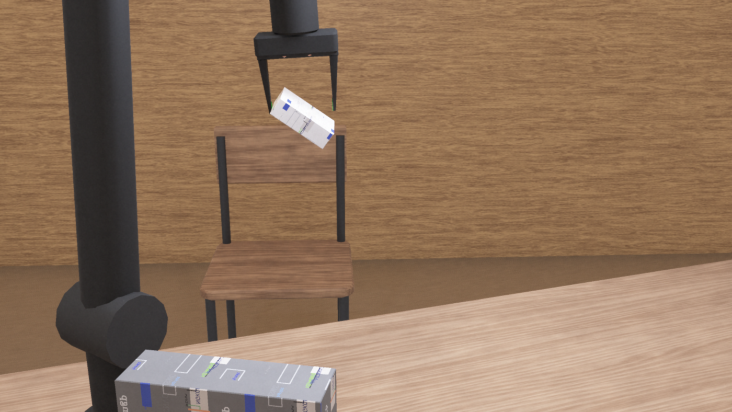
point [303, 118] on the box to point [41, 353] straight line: 206.6 centimeters
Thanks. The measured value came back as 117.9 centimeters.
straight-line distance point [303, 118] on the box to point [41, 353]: 117.9 centimeters
